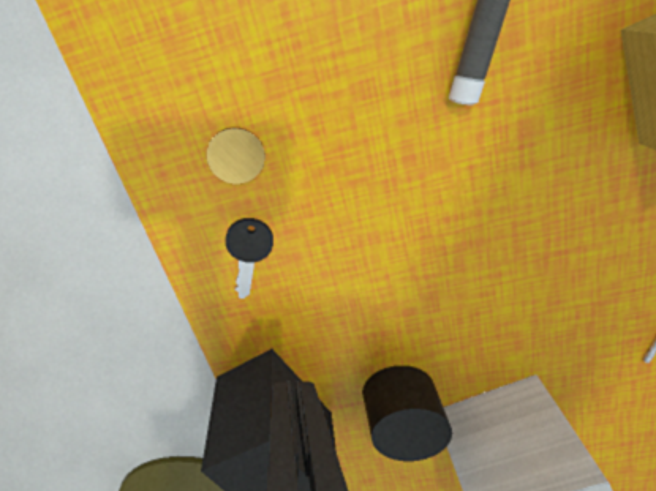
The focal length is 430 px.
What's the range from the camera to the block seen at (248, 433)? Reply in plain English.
It's roughly 19.7 cm from the lens.
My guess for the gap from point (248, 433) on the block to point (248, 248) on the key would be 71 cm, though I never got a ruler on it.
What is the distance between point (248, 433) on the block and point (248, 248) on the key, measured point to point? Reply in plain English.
8.1 cm
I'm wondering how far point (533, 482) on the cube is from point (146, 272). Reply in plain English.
They're about 19.8 cm apart.
